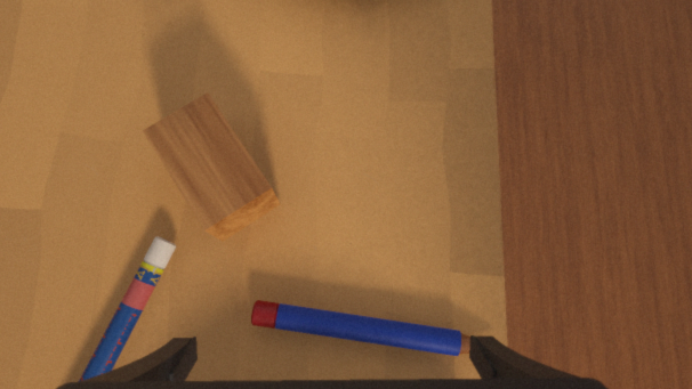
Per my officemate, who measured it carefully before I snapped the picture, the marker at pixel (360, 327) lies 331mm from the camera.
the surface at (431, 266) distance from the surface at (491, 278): 46mm.
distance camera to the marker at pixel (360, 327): 331mm.
